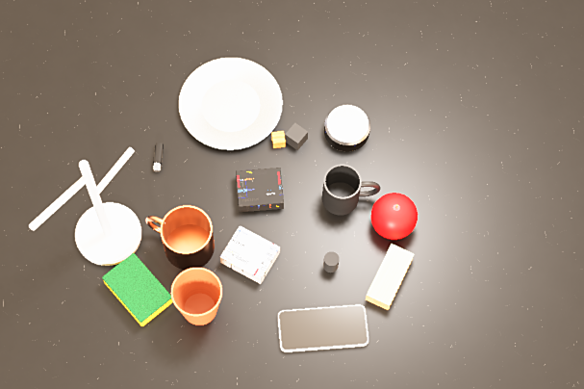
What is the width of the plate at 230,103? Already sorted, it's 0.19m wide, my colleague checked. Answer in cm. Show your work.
Actual size = 19.0 cm (from the question)
Answer: 19.0 cm
